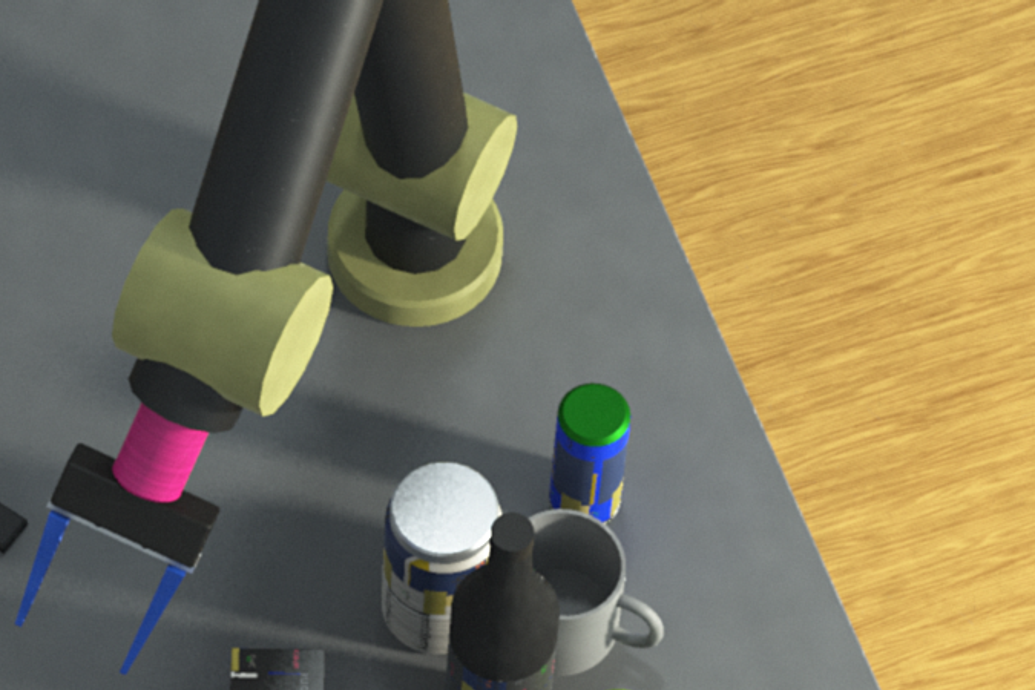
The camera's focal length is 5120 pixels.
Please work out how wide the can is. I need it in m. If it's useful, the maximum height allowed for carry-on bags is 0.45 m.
approximately 0.05 m
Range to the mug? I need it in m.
approximately 3.78 m
